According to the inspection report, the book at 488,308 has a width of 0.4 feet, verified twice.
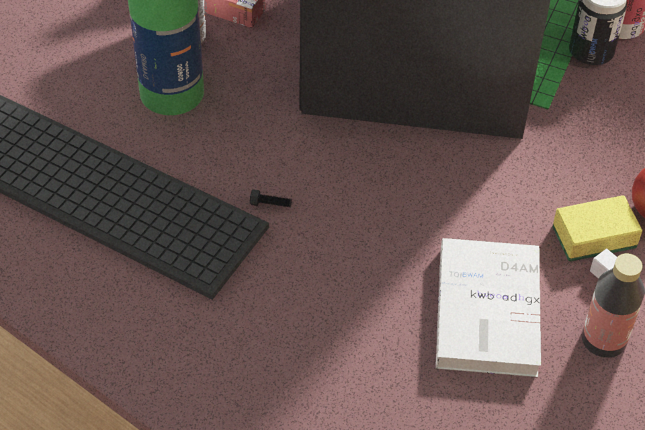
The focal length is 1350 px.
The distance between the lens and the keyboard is 5.7 feet.
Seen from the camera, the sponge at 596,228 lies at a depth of 5.5 feet.
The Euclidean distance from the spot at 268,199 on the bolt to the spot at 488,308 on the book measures 1.1 feet.
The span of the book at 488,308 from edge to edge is 0.4 feet.
